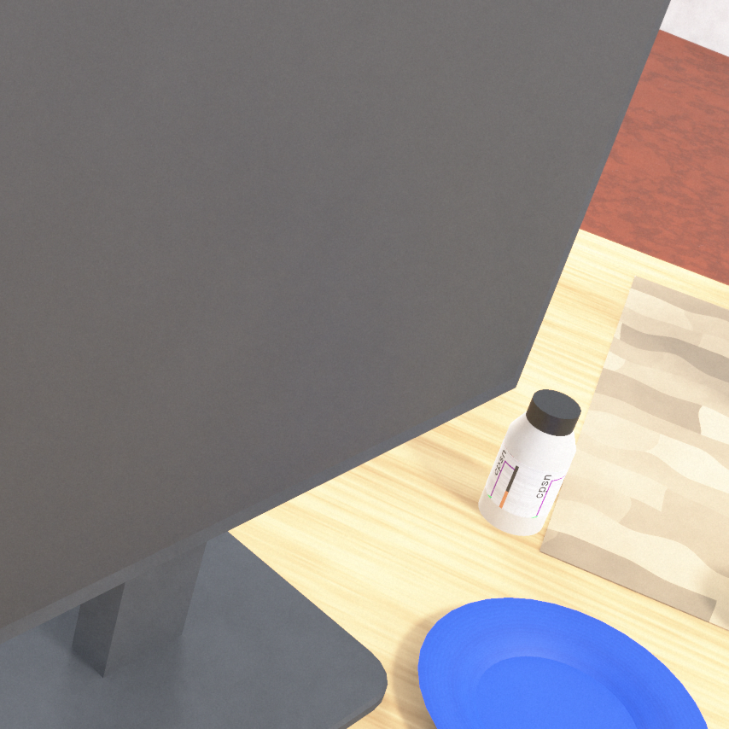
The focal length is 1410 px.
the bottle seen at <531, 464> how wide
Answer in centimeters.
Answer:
roughly 4.2 cm
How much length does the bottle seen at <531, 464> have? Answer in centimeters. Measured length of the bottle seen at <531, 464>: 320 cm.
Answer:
Roughly 9.4 cm. The 320 cm figure must have the wrong number or unit.
